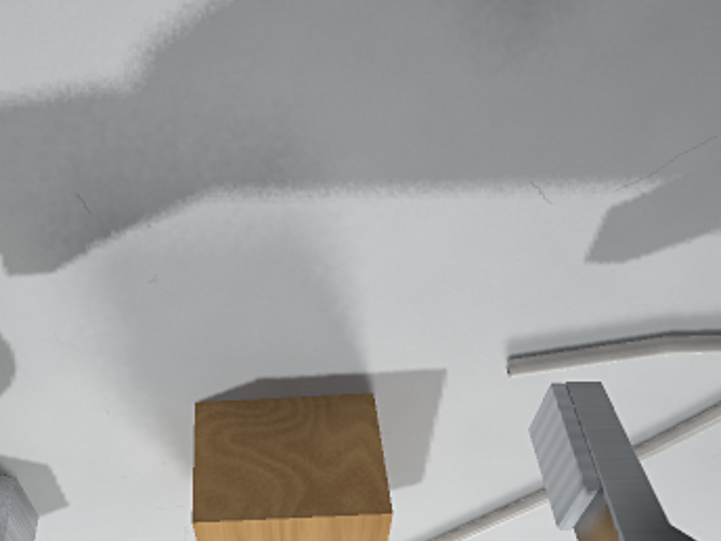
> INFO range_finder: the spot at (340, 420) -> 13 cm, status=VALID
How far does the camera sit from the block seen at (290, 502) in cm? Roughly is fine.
12 cm
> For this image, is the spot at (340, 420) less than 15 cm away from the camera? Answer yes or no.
Yes
